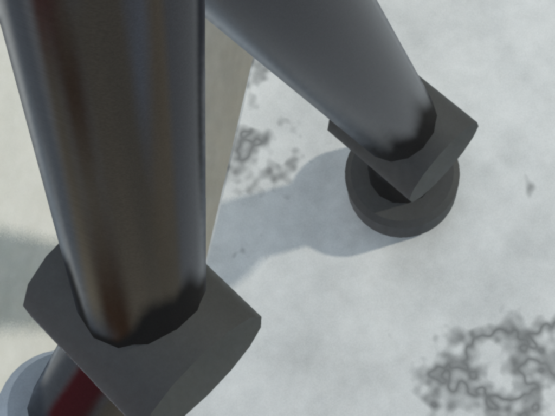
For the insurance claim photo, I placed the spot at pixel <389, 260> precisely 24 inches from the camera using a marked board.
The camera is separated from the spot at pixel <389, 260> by 24 inches.
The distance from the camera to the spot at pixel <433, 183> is 20.4 inches.
